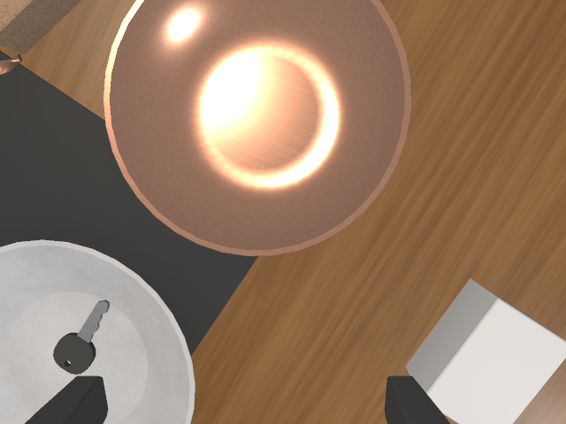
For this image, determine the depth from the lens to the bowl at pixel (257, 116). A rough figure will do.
approx. 22 centimetres
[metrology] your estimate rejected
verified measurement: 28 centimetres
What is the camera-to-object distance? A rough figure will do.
28 centimetres
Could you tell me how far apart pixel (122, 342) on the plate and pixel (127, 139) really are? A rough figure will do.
approx. 16 centimetres
